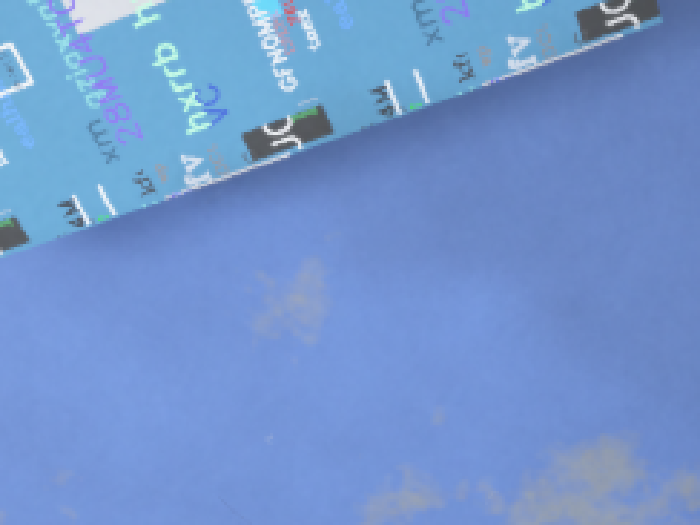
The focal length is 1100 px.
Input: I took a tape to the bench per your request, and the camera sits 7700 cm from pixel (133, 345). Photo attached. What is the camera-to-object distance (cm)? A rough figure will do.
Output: It looks closer to 38 cm, so I'd double-check that 7700 cm.
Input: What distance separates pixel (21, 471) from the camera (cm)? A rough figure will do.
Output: It's roughly 41 cm from the lens.
